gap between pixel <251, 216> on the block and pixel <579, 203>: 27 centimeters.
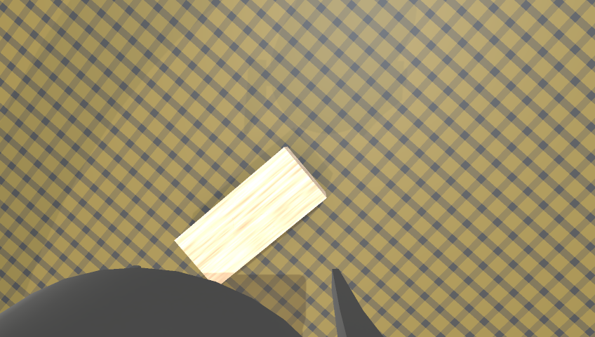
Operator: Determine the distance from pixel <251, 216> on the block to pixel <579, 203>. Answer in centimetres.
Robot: 27
